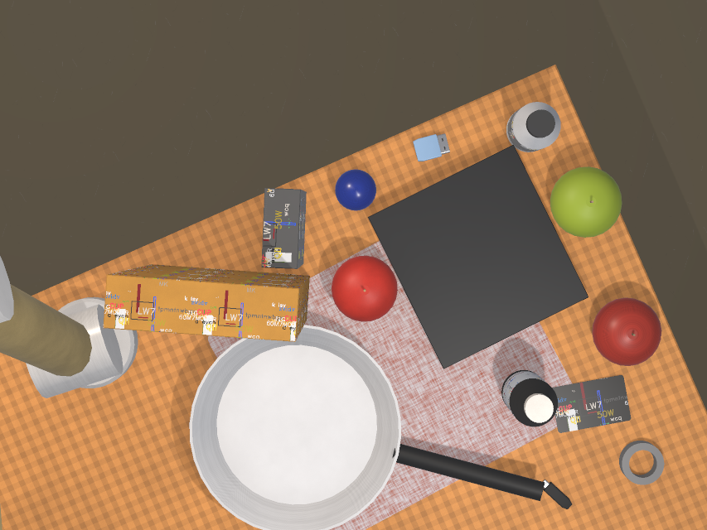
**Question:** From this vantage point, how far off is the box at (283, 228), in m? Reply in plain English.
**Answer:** The camera is separated from the box at (283, 228) by 1.56 meters.

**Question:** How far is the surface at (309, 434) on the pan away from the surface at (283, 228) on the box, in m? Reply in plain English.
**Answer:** From the surface at (309, 434) on the pan to the surface at (283, 228) on the box it is 0.29 meters.

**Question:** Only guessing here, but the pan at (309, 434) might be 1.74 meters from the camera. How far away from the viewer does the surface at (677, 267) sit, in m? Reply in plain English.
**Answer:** The distance from the camera to the surface at (677, 267) is 2.65 meters.

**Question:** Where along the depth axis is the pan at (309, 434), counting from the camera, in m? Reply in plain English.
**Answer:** Relative to the camera, the pan at (309, 434) sits at a depth of 1.73 meters.

